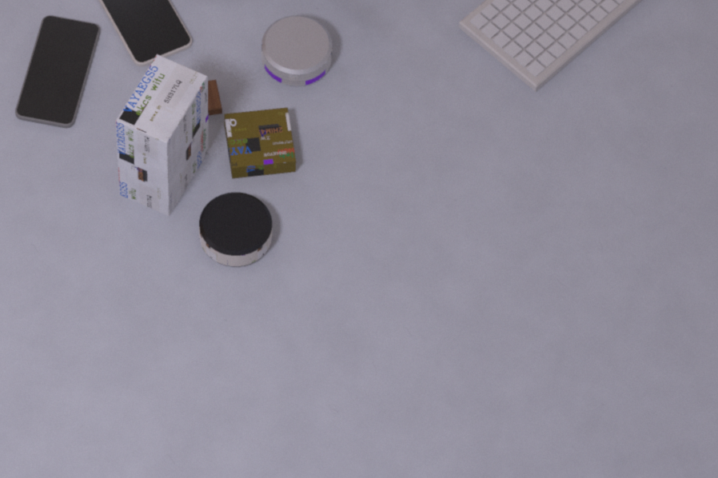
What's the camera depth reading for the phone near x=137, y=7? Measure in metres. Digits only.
3.83

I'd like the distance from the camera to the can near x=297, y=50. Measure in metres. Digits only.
3.78

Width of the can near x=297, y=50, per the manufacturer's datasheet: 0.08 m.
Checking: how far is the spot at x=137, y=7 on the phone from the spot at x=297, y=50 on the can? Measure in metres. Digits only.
0.2

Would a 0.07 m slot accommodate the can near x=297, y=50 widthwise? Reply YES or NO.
NO.

